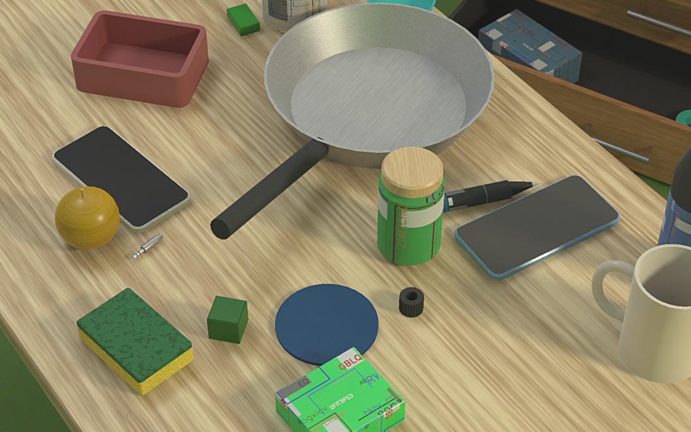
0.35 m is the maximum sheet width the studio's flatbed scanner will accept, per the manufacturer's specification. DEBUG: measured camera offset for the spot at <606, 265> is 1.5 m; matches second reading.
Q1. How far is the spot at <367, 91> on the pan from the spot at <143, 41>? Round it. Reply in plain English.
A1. As the crow flies, the spot at <367, 91> on the pan to the spot at <143, 41> is 0.3 m.

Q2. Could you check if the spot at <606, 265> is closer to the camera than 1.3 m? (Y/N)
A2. N

